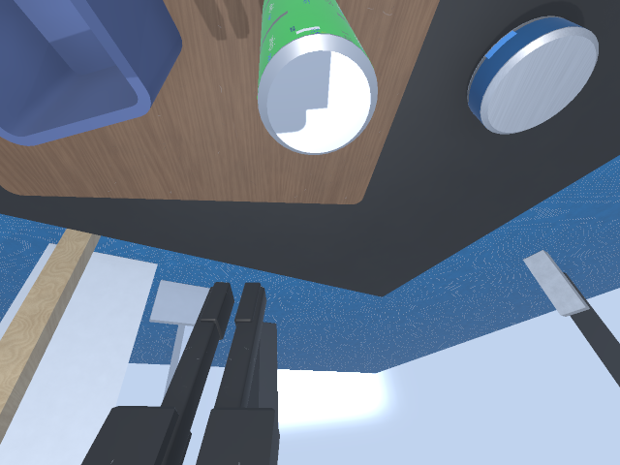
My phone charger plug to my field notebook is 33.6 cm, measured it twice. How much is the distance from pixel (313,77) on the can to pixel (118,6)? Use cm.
11.6 cm
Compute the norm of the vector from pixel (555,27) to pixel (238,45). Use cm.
23.3 cm
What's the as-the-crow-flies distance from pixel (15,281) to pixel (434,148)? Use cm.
277.3 cm
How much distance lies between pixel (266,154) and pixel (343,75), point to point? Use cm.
19.3 cm
